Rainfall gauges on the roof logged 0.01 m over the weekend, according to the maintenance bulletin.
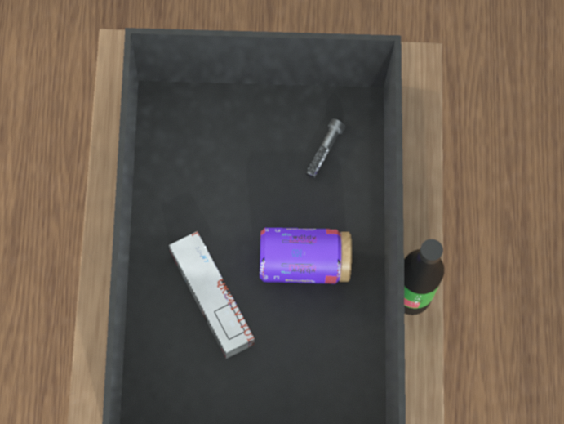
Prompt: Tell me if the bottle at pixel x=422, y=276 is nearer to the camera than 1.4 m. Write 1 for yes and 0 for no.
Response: 0

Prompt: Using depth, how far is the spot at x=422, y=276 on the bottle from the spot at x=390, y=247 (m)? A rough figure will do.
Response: 0.1 m

